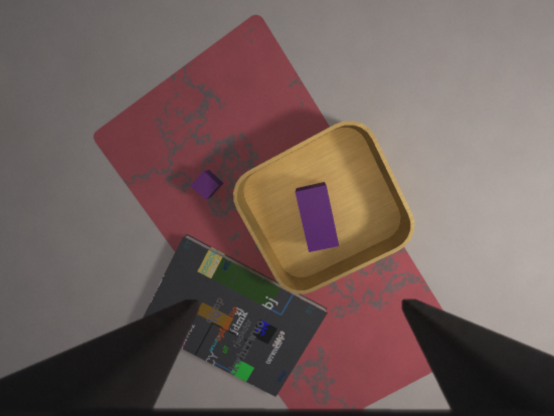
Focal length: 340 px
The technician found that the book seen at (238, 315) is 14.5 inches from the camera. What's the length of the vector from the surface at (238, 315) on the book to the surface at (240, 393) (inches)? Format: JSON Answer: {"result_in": 4.2}
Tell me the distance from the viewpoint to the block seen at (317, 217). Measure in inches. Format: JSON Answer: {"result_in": 12.5}
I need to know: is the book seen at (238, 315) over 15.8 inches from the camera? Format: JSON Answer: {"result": false}
